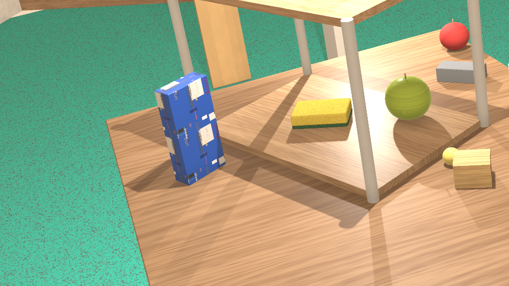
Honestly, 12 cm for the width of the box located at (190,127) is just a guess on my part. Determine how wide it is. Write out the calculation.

Depth ≈ 152.8 cm
Opposite edges: (164, 135), (216, 122)
Span in the image = √((216 - 164)² + (135 - 122)²) = 54 px
Focal length ≈ 880 px
True span = depth × span in the image / focal length = 152.8 × 54 / 880 = 9.4 cm
